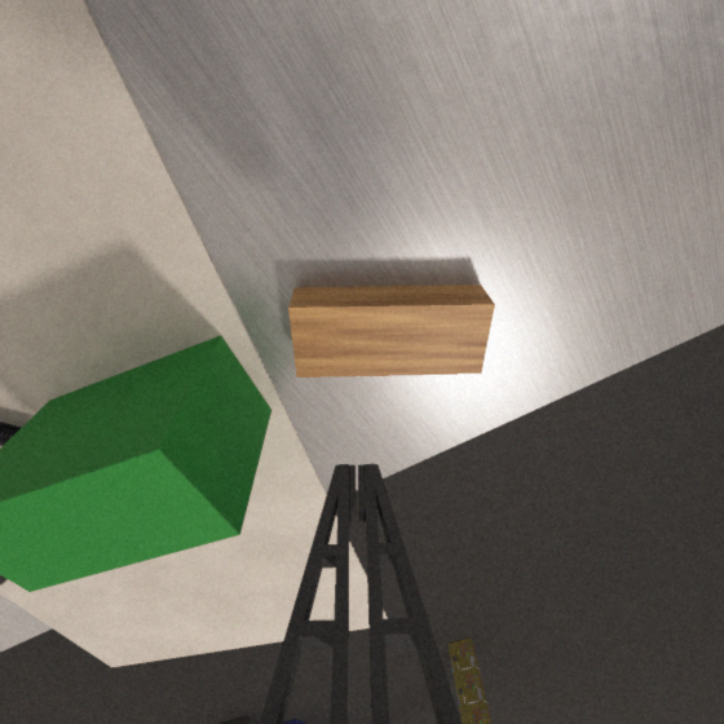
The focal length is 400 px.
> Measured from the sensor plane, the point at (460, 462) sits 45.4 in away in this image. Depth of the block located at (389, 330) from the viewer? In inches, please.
6.9 in
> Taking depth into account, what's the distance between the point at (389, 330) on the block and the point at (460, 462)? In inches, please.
41.8 in
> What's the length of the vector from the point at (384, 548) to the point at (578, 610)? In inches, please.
81.5 in
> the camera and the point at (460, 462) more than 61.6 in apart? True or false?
false
